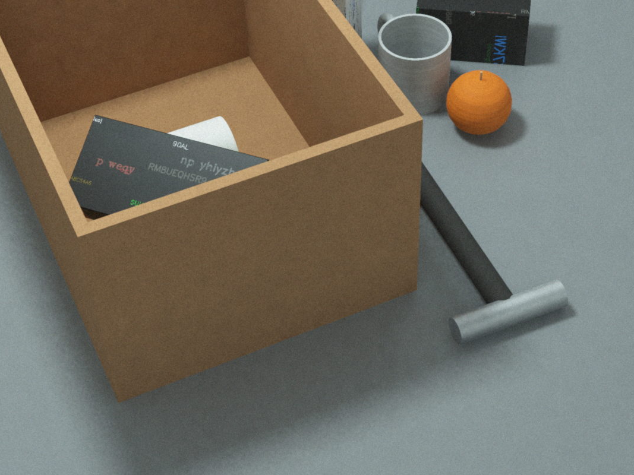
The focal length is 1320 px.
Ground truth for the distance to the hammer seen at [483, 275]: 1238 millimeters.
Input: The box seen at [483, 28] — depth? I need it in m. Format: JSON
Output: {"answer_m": 1.445}
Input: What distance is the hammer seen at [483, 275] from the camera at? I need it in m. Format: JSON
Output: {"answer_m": 1.238}
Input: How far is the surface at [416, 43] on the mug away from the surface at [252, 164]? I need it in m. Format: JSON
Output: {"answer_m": 0.32}
